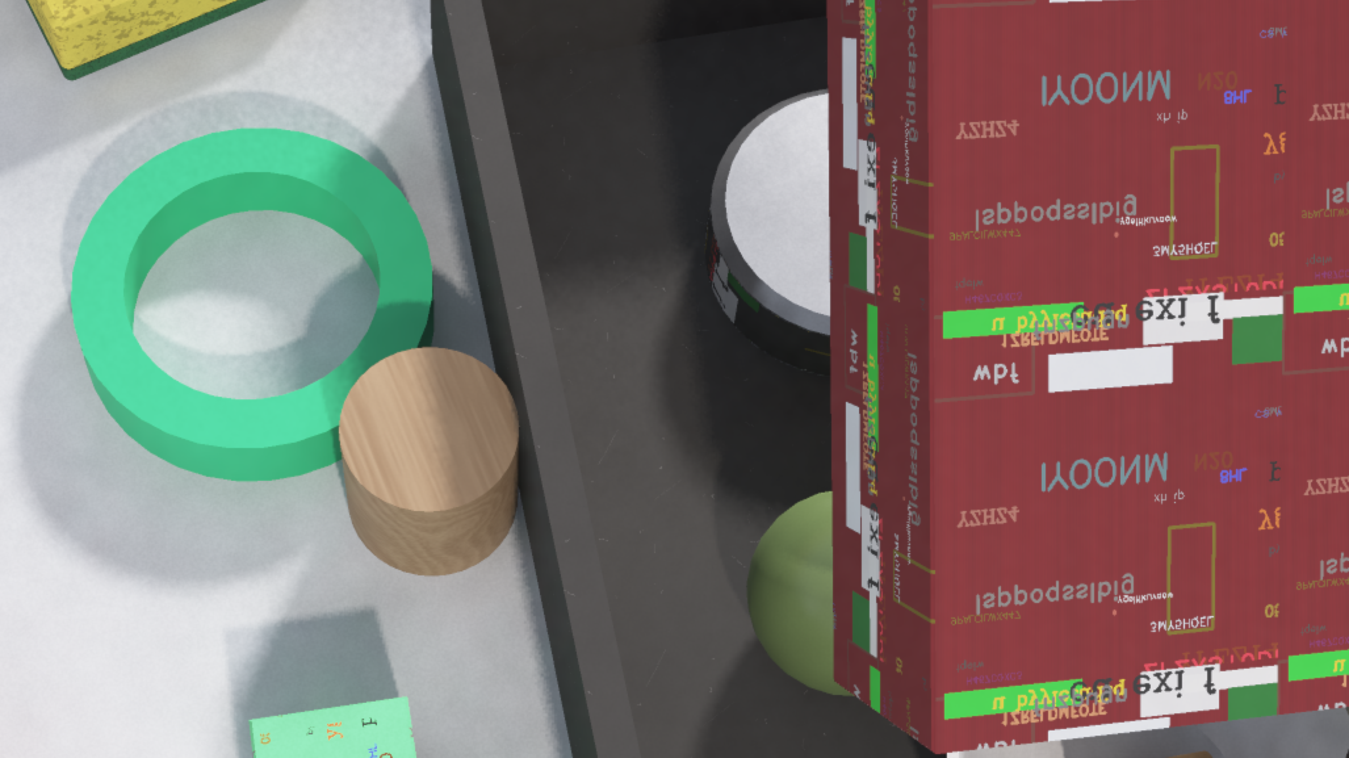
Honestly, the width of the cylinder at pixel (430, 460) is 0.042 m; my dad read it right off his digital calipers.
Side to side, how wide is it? 0.042 m
